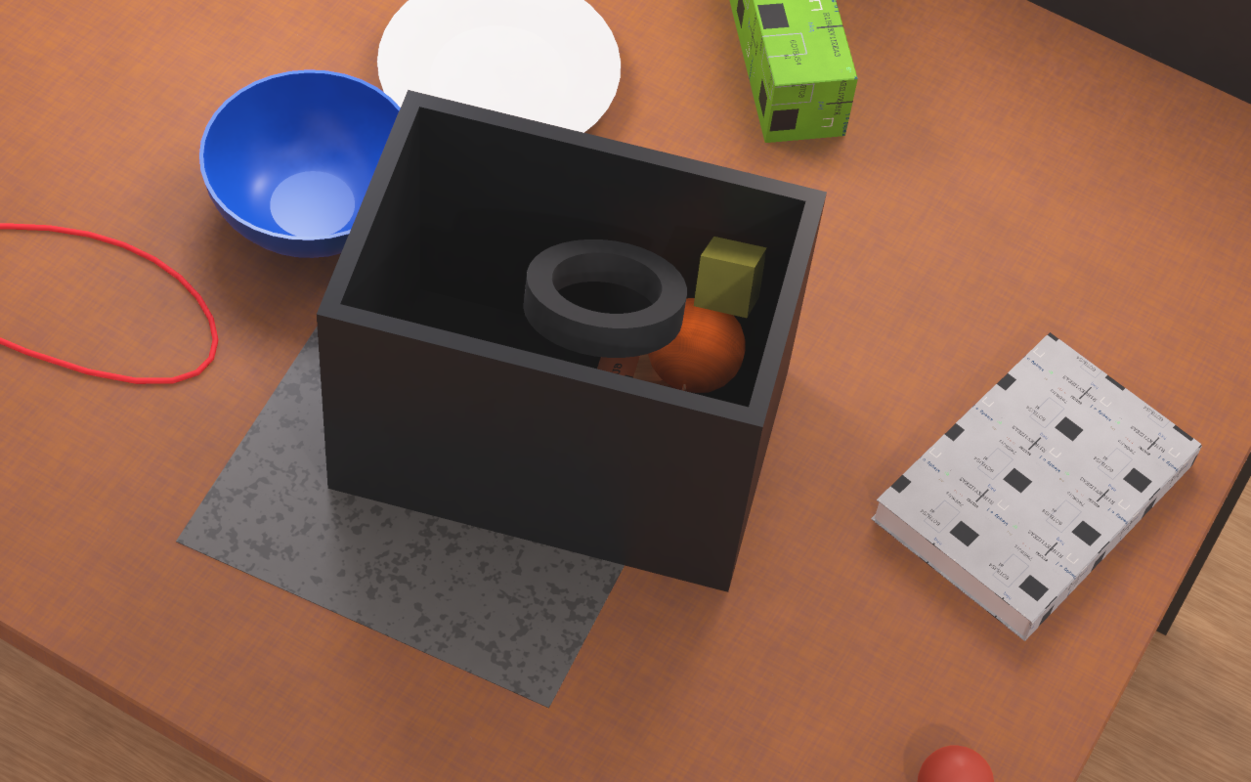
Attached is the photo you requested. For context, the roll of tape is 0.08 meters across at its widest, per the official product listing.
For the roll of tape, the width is 0.08 meters.
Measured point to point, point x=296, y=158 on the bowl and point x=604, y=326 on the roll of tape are 0.31 meters apart.
